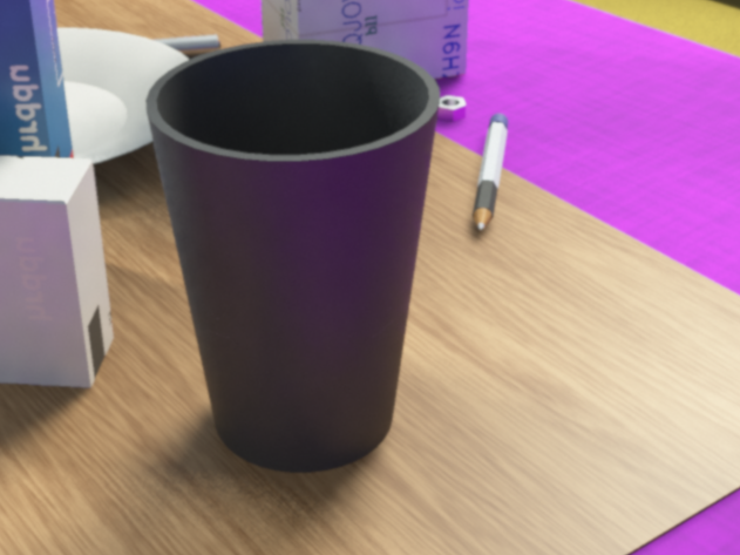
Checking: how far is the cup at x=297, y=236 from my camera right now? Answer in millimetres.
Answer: Roughly 348 millimetres
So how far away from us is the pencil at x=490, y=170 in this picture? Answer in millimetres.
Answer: Roughly 553 millimetres
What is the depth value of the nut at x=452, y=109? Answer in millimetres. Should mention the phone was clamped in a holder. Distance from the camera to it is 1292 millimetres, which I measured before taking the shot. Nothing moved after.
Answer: 1292 millimetres
